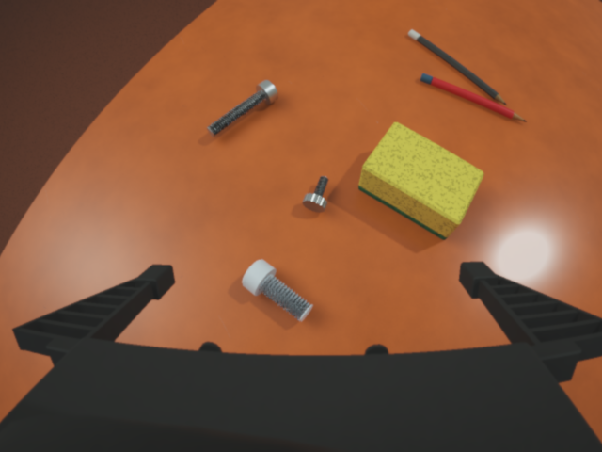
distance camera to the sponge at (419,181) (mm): 266
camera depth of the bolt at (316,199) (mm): 284
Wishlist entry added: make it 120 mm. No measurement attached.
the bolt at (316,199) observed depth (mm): 284
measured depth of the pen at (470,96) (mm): 335
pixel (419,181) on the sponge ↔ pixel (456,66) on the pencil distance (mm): 188
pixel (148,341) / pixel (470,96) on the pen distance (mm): 379
